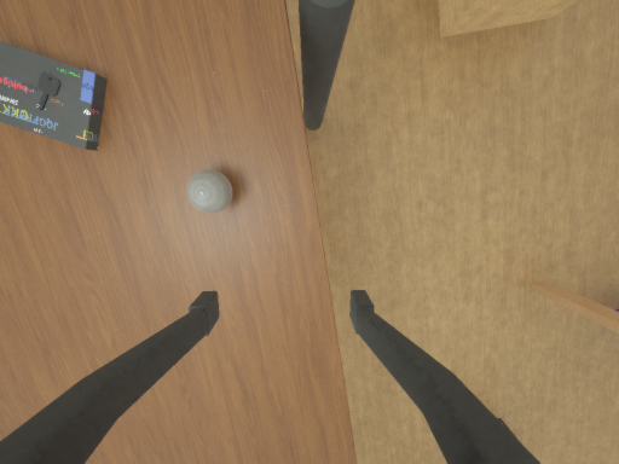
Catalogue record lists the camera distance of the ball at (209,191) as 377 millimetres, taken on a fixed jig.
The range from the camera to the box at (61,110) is 391 millimetres.
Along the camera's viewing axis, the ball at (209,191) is 377 millimetres out.
